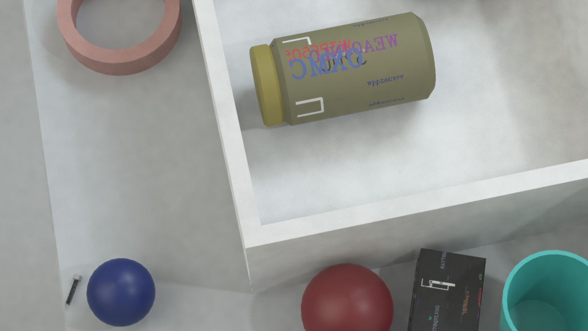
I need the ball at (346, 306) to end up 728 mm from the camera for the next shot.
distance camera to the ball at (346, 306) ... 818 mm
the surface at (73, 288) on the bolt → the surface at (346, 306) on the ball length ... 214 mm
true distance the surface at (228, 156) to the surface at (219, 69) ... 66 mm
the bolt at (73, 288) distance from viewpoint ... 887 mm
